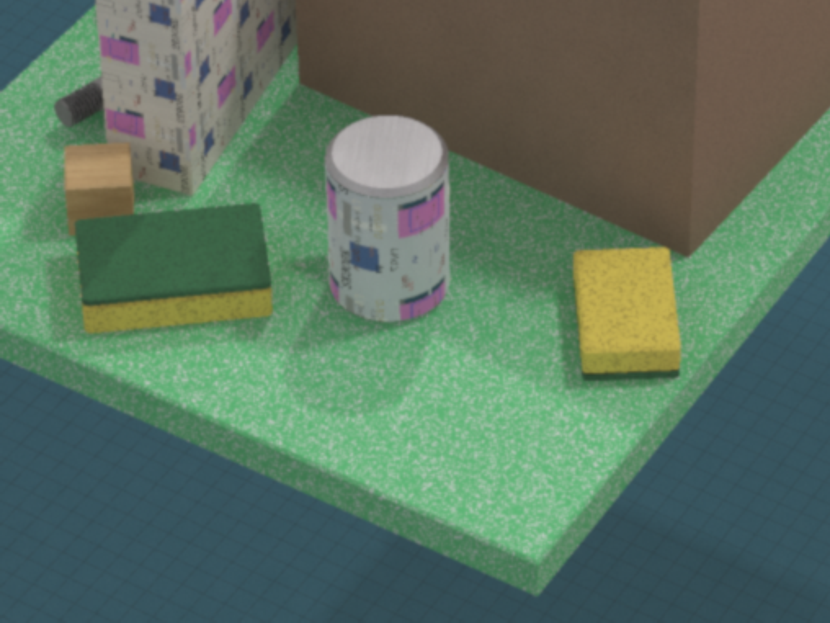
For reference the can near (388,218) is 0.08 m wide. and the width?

0.08 m

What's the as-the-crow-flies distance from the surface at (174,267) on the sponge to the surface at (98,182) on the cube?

About 0.09 m

